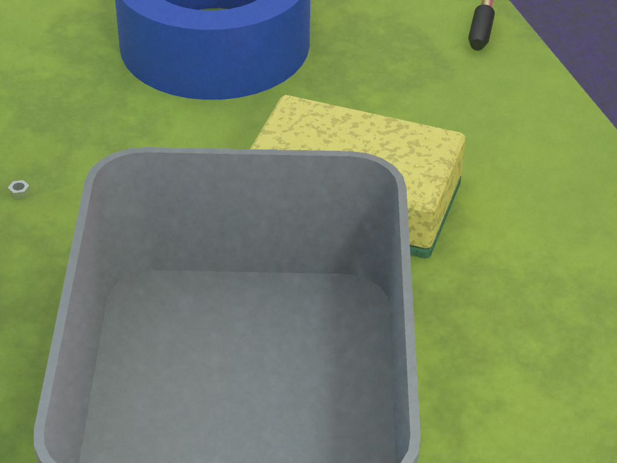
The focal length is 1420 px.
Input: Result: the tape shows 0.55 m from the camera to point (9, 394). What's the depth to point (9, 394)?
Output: 0.55 m.
